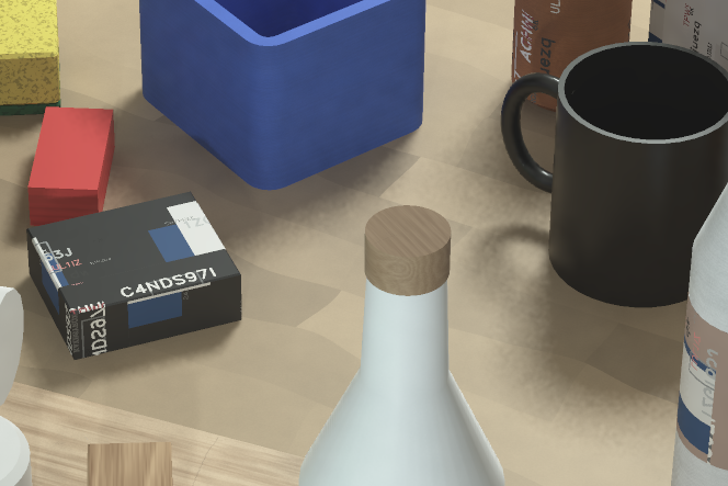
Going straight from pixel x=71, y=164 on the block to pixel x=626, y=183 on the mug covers 0.29 m.
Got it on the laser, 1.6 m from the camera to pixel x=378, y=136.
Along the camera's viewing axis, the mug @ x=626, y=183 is 1.46 m out.
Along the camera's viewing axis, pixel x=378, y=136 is 1.6 m out.
